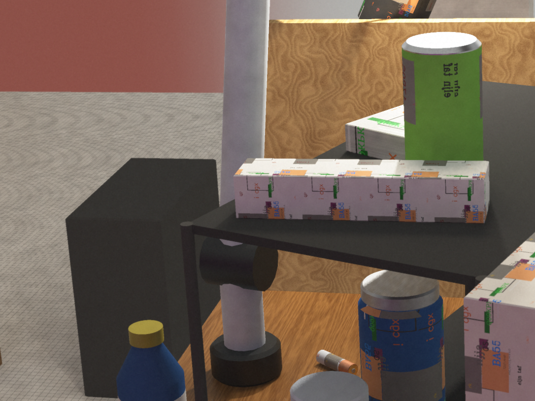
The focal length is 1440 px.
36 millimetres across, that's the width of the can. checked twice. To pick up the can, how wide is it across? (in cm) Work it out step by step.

Actual size = 3.6 cm (your figure)
So the width is 3.6 cm.
